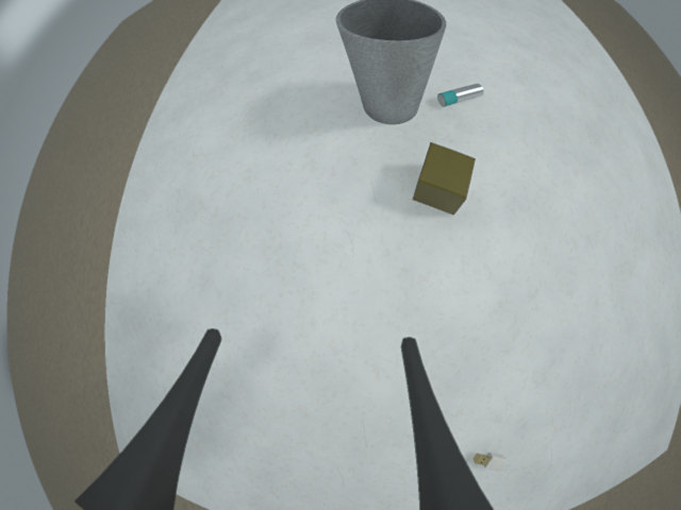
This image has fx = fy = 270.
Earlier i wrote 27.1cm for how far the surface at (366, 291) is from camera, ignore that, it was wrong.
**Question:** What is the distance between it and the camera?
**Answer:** Roughly 19.4cm

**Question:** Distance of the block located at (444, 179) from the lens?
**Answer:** Roughly 16.5cm

